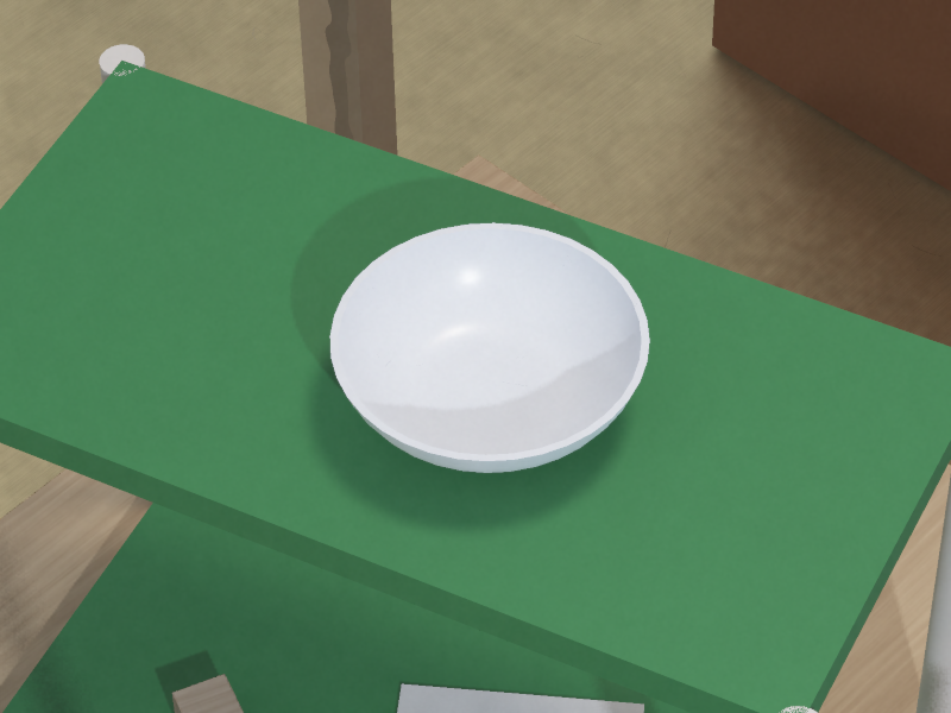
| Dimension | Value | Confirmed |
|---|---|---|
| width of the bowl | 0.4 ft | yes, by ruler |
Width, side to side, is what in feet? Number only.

0.4

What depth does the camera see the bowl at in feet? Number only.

4.4

